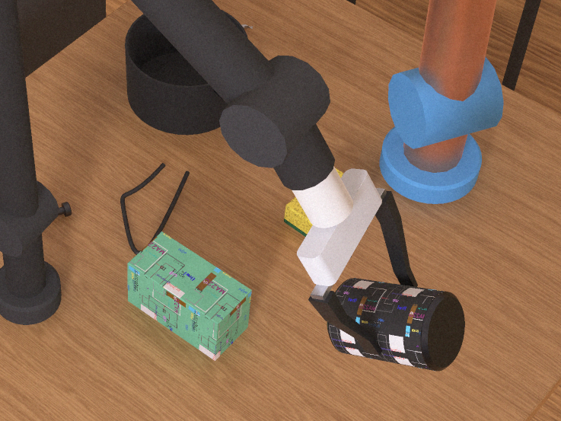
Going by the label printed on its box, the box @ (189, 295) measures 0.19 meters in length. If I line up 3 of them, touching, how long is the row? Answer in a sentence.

It works out to 0.57 meters.

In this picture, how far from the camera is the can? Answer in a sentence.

The can has a depth from the camera of 1.5 meters.

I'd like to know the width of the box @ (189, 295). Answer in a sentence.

The true width of the box @ (189, 295) is 0.12 meters.

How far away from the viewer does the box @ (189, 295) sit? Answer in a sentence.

The distance between the lens and the box @ (189, 295) is 1.94 meters.

